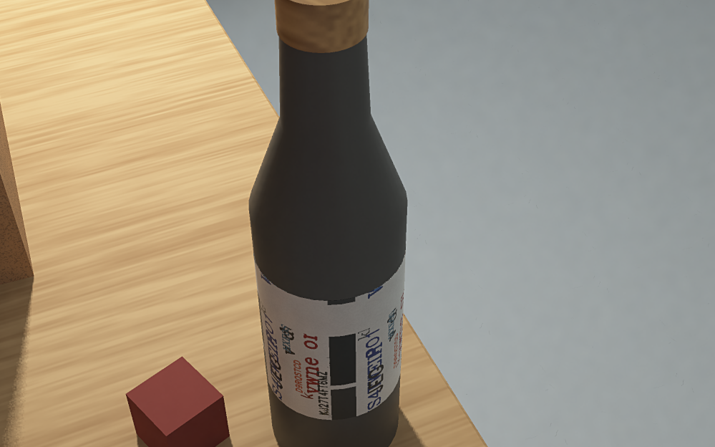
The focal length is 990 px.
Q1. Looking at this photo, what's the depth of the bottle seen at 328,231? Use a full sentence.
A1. Along the camera's viewing axis, the bottle seen at 328,231 is 35 centimeters out.

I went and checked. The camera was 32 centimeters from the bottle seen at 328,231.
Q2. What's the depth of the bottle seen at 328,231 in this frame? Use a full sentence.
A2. The camera sees the bottle seen at 328,231 at a depth of 32 centimeters.

